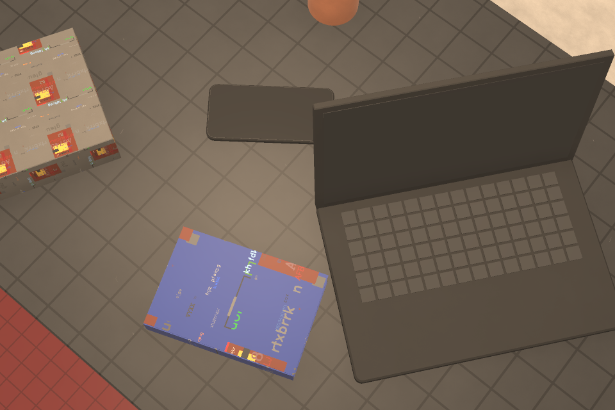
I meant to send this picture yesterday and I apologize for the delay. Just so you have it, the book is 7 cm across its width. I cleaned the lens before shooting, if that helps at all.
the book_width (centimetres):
7
